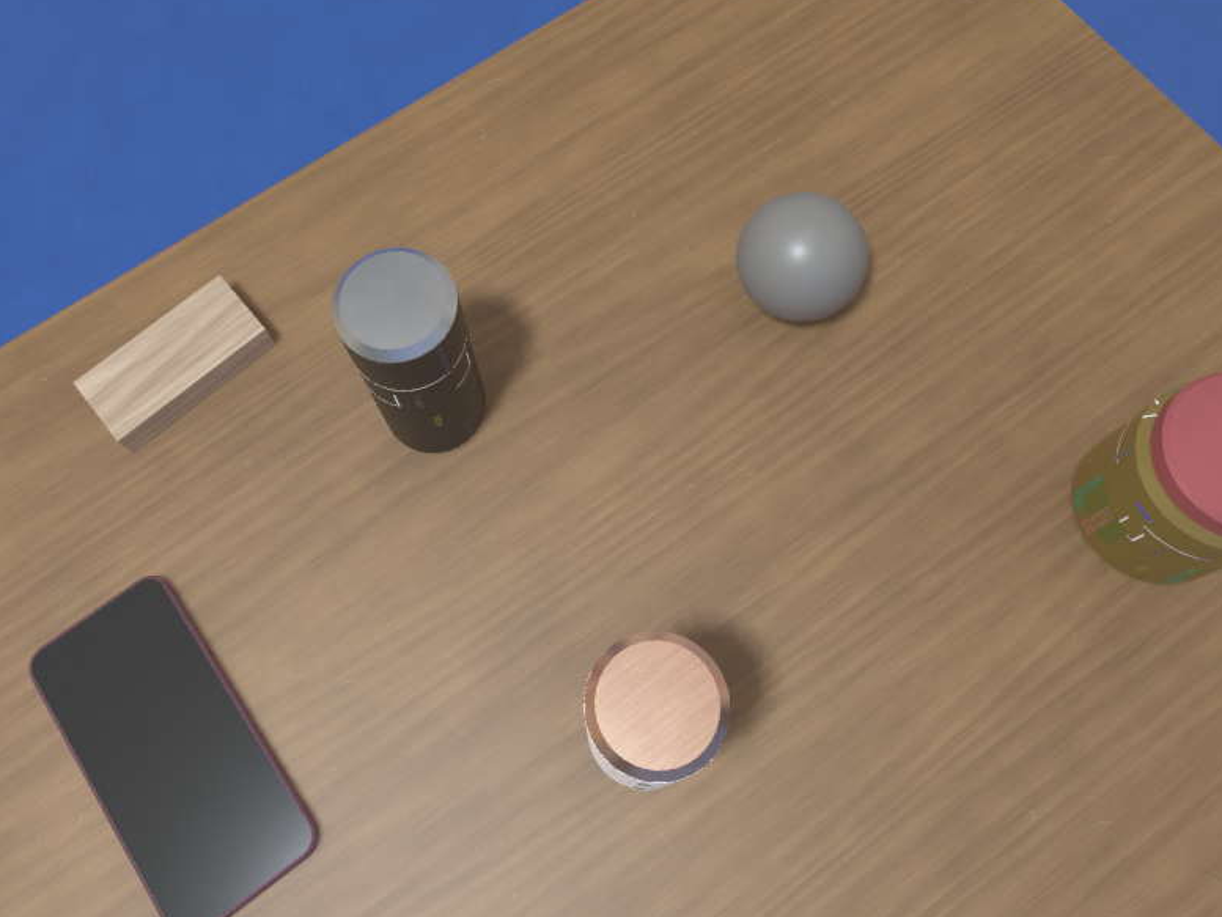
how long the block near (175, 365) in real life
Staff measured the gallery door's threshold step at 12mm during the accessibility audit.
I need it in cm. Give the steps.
Distance ≈ 58.4 cm
Endpoints: (101, 419), (248, 309)
Apparent size = √((248 − 101)² + (419 − 309)²) = 184 px
Focal length ≈ 1130 px
Physical size = distance × apparent size ÷ focal length = 58.4 × 184 ÷ 1130 = 9.5 cm
